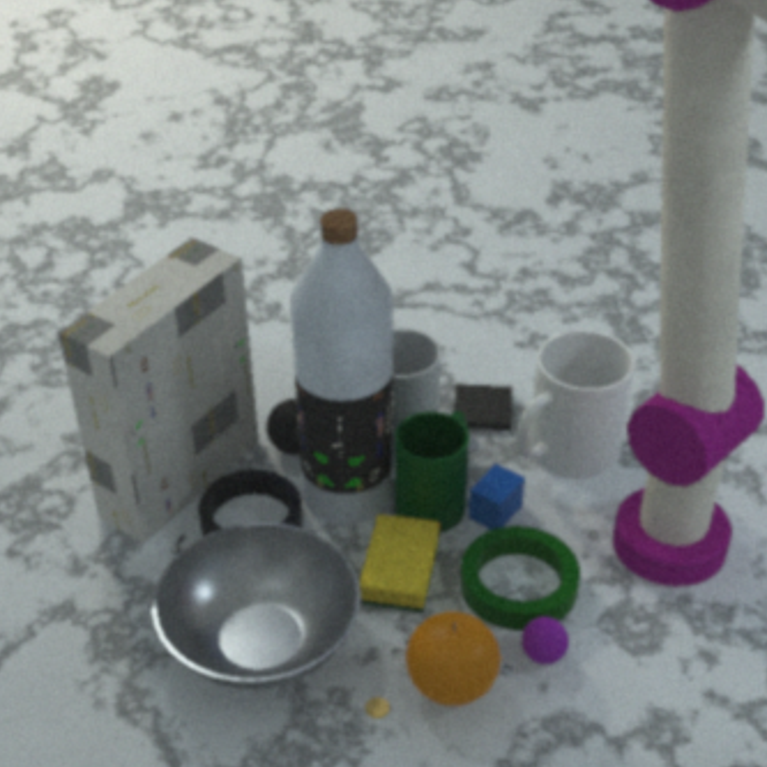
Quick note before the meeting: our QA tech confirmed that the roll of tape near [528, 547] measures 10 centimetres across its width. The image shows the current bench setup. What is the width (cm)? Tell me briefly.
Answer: 10 centimeters wide.
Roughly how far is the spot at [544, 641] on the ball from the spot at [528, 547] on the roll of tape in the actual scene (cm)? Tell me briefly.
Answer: It comes to 12.7 centimeters.
